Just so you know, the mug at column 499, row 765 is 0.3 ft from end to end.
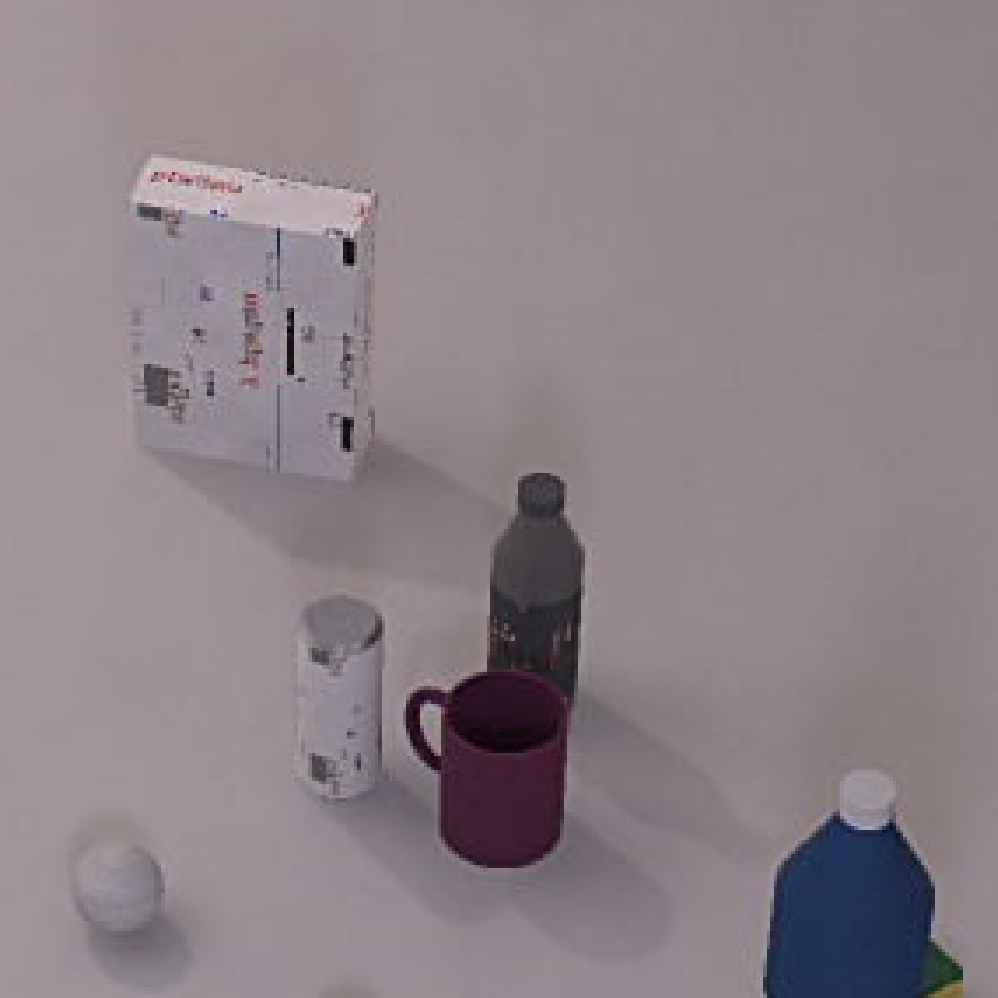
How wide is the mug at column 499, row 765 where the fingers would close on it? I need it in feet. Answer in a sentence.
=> In reality, the mug at column 499, row 765 is 0.2 ft wide.
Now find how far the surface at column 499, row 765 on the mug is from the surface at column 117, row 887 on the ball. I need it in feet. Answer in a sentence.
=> A string stretched from the surface at column 117, row 887 on the ball to the surface at column 499, row 765 on the mug would measure 0.6 ft.
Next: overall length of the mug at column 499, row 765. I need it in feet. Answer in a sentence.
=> The overall length of the mug at column 499, row 765 works out to 0.3 ft.
